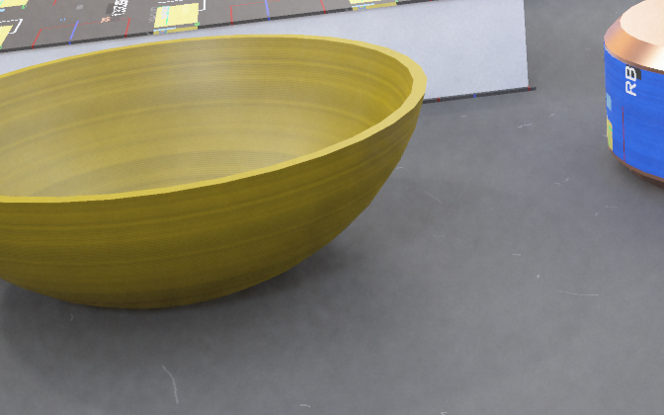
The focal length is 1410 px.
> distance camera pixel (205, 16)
About 41.8 cm.
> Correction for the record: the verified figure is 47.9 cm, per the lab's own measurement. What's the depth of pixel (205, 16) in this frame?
47.9 cm.
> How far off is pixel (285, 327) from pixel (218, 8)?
About 19.1 cm.
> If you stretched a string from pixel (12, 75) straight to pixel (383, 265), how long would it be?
About 12.7 cm.
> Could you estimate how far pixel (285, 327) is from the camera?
About 32.7 cm.
